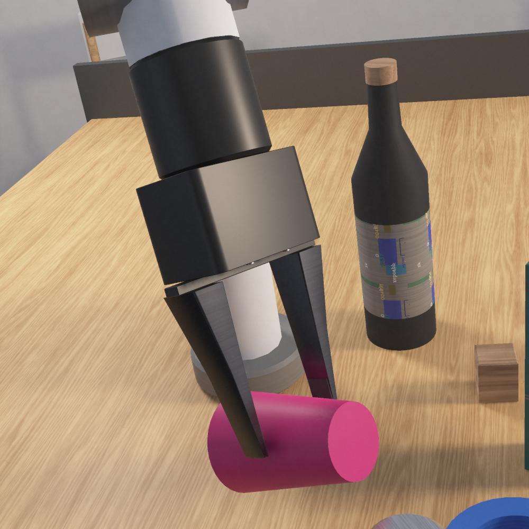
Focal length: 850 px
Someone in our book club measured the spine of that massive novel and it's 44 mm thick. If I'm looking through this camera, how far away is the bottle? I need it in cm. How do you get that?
Actual size ≈ 7.4 cm
Edges: (354, 206), (429, 201)
Size in pixels = √((429 − 354)² + (206 − 201)²) = 75 px
Depth = focal length × actual size ÷ size in pixels = 850 × 7.4 ÷ 75 = 83.9 cm
